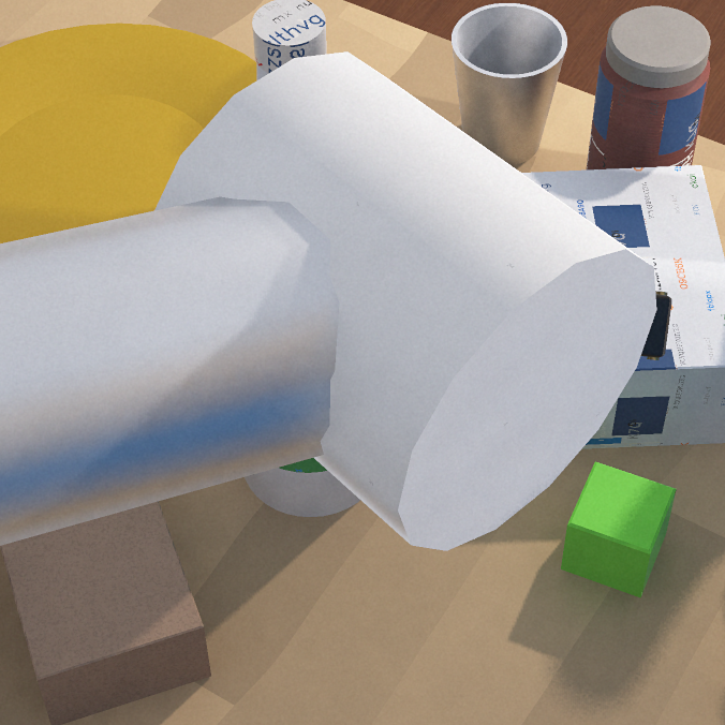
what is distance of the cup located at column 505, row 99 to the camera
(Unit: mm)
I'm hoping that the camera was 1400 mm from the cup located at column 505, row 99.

approx. 1017 mm

